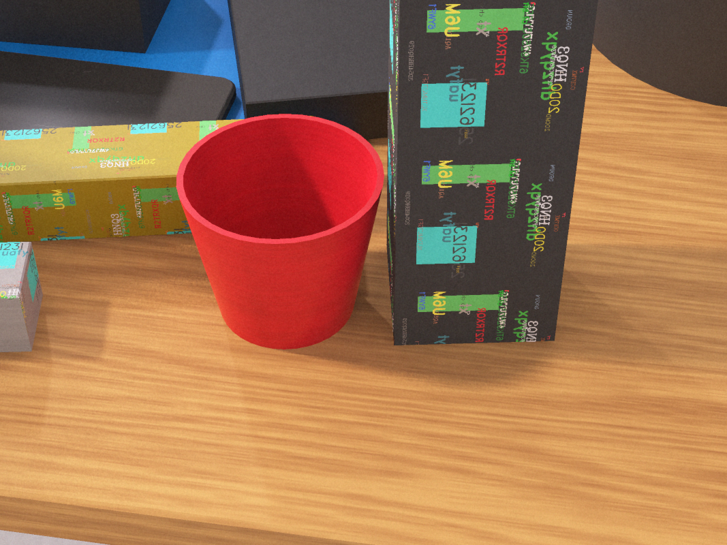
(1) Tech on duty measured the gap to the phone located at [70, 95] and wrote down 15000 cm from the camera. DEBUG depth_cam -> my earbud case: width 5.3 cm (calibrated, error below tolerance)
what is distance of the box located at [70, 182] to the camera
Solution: 66.4 cm
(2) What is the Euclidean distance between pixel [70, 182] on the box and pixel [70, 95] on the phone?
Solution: 11.7 cm
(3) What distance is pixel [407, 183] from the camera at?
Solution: 57.1 cm
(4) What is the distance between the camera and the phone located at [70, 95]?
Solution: That 15000 cm doesn't fit this picture. I'd estimate 76.6 cm.
